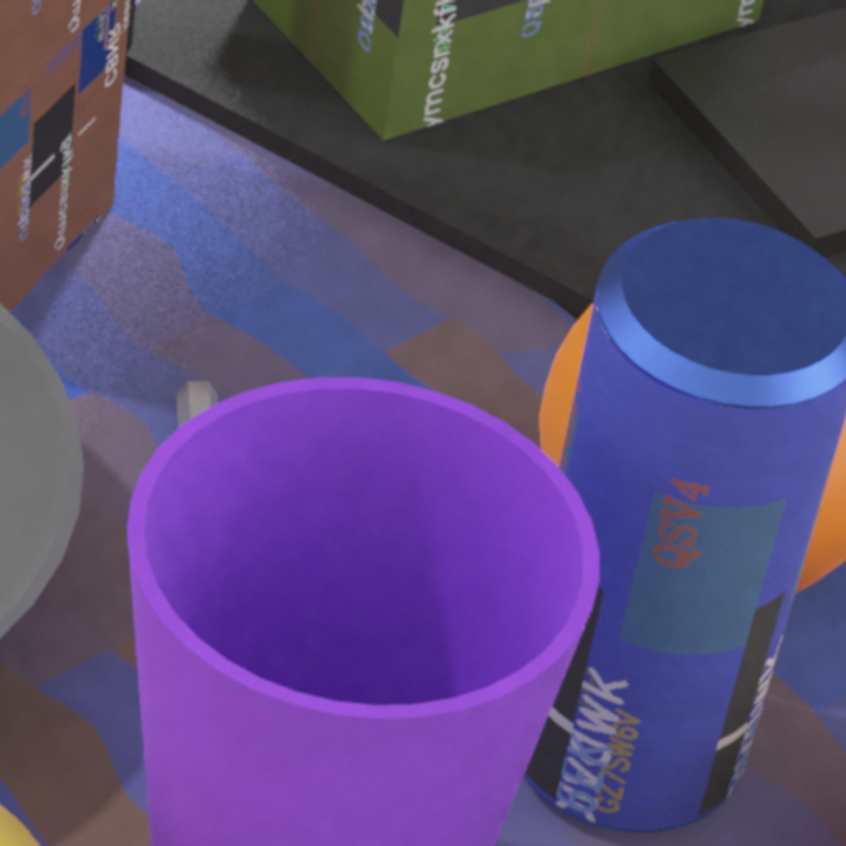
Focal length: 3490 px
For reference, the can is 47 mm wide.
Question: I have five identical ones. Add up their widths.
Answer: That would be 235 mm.

